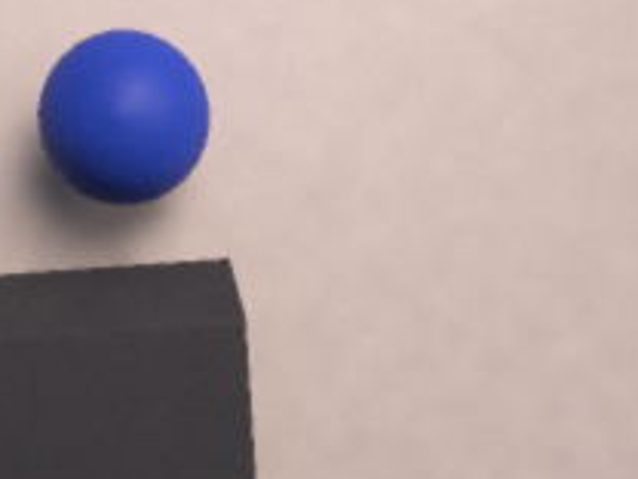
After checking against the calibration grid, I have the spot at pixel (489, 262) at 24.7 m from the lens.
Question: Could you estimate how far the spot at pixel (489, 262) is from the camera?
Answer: About 24.7 cm, going by the photo. Is 24.7 m a typo?

